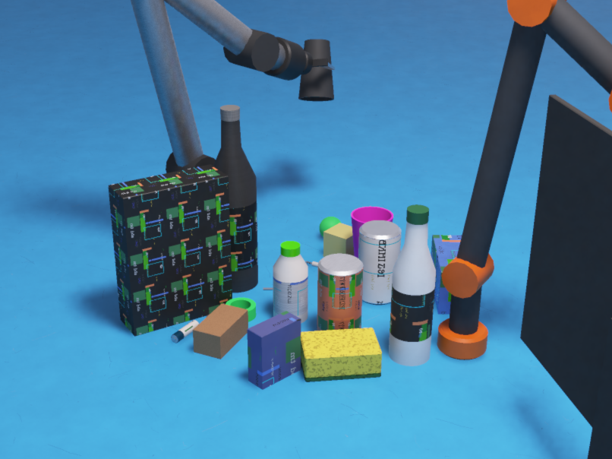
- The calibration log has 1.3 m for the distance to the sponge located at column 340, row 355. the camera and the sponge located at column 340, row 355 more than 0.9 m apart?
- Yes
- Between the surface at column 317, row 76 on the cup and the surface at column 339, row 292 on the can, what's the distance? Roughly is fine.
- 0.5 m
